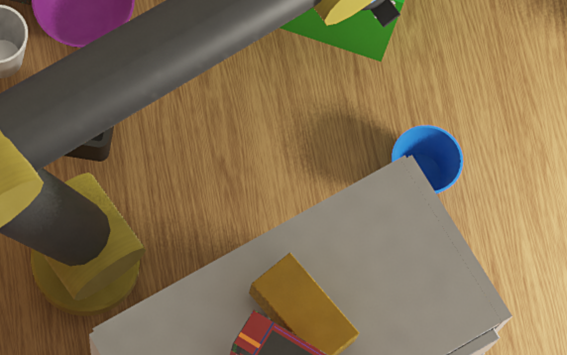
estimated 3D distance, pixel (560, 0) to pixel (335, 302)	0.8 m
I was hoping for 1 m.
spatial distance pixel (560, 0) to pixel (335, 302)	0.8 m
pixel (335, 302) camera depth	2 m
